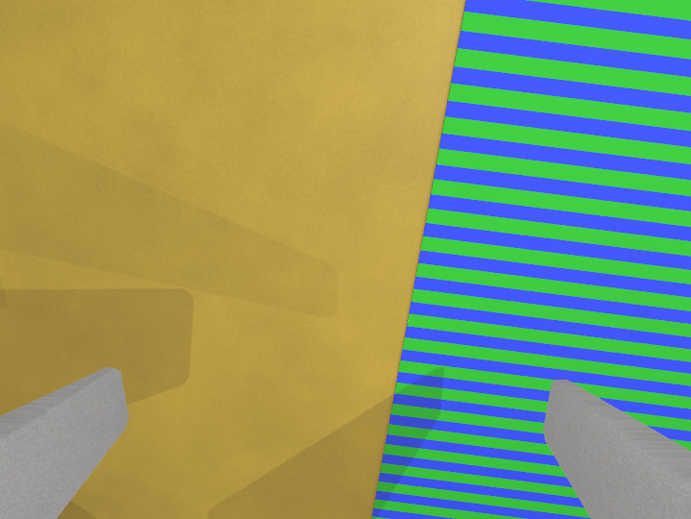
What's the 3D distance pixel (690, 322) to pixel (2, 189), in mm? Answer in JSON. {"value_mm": 228}
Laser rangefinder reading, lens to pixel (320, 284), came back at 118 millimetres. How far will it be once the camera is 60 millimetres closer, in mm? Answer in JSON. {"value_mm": 58}
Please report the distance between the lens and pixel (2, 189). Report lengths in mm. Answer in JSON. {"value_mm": 114}
